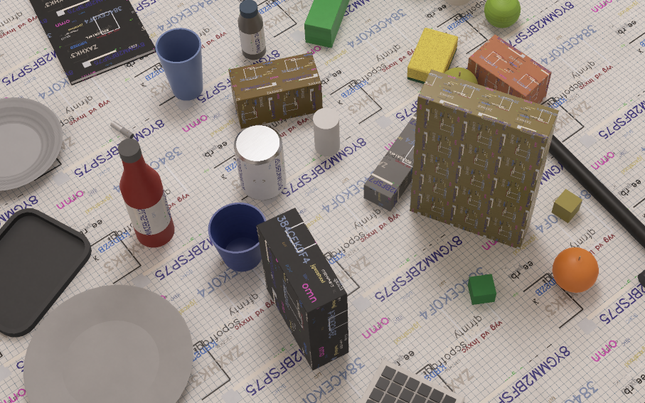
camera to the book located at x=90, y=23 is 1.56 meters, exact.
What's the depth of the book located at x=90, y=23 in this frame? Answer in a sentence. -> In camera coordinates, the book located at x=90, y=23 has a depth of 1.56 meters.
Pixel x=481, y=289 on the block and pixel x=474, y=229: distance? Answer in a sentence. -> Going straight from pixel x=481, y=289 on the block to pixel x=474, y=229 covers 0.09 meters.
